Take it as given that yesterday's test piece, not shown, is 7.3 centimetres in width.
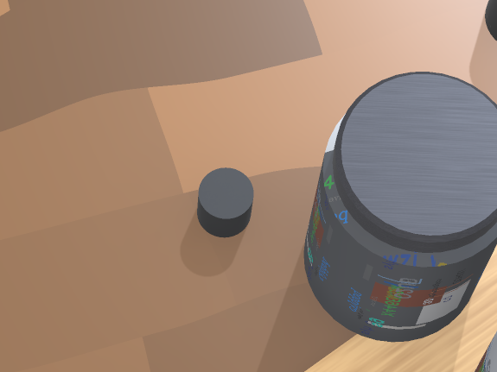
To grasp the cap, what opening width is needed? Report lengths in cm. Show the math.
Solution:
Distance from the camera ≈ 78.0 cm
Edge pixels: (198, 199), (251, 205)
Apparent size = sqrt((251 - 198)^2 + (205 - 199)^2) = 53 px
Focal length ≈ 1870 px
True size = distance from the camera * apparent size / focal length = 78.0 * 53 / 1870 = 2.2 cm
